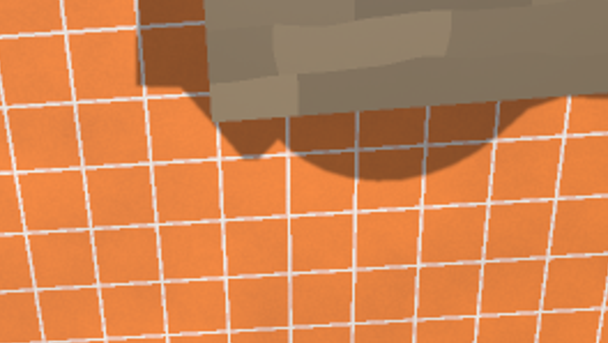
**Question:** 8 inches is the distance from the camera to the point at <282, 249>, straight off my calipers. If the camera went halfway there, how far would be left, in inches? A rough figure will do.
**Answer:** That would be 4 inches.

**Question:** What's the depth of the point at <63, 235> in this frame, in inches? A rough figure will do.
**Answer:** The range from the camera to the point at <63, 235> is 8 inches.

